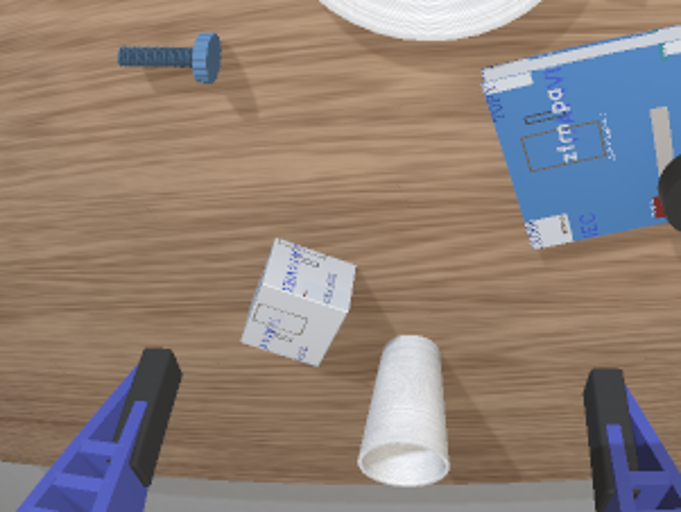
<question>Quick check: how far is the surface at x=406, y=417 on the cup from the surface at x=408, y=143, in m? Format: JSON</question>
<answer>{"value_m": 0.191}</answer>
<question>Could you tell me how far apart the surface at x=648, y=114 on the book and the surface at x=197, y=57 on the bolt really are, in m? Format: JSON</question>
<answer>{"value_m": 0.252}</answer>
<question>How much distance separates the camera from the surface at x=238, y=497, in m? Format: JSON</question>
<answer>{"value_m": 2.64}</answer>
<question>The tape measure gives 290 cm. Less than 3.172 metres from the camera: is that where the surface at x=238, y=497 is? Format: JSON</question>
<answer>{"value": true}</answer>
